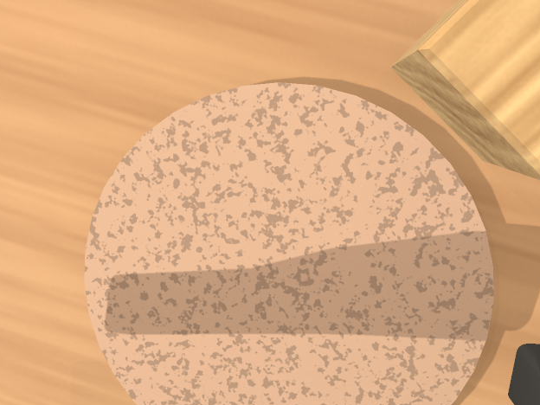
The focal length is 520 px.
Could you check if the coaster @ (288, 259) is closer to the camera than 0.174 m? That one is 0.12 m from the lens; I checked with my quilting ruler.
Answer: yes
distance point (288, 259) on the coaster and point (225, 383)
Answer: 0.036 m
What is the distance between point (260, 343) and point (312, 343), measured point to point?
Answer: 0.013 m
